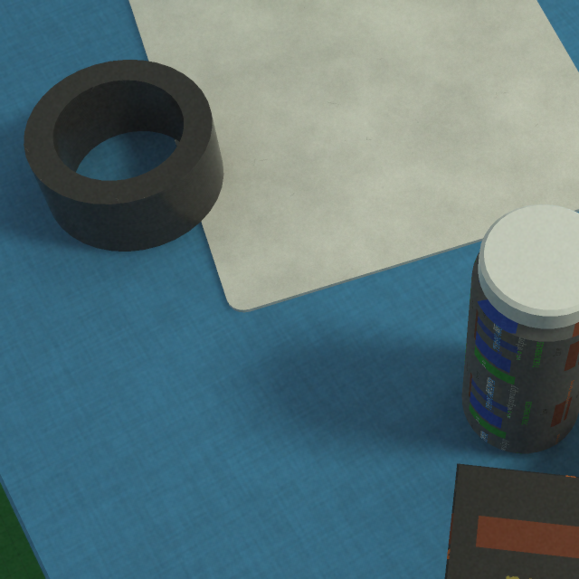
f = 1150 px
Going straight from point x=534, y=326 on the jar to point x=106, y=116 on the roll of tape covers 34.7 centimetres.
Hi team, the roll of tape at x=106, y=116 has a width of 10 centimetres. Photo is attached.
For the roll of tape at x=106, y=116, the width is 10 centimetres.
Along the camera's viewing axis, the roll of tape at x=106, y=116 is 68.2 centimetres out.
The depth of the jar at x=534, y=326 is 48.3 centimetres.
